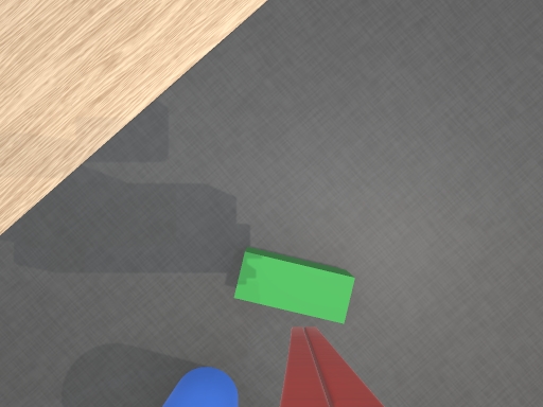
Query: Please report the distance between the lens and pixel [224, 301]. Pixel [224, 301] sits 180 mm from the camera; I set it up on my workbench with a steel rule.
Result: 180 mm
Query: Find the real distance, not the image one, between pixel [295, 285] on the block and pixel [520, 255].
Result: 155 mm
